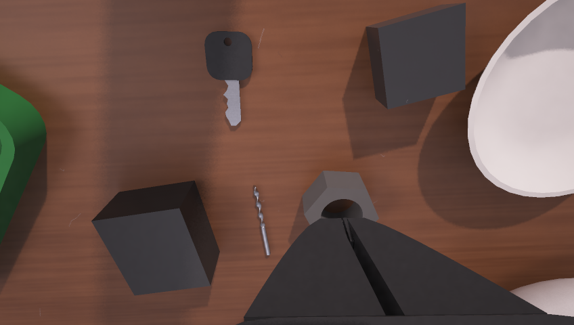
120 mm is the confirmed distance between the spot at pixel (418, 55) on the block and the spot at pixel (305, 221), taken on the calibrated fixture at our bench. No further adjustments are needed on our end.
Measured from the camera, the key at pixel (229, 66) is 150 mm away.
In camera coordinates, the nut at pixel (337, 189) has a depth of 163 mm.
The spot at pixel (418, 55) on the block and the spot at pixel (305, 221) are 120 mm apart.
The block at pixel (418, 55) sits 131 mm from the camera.
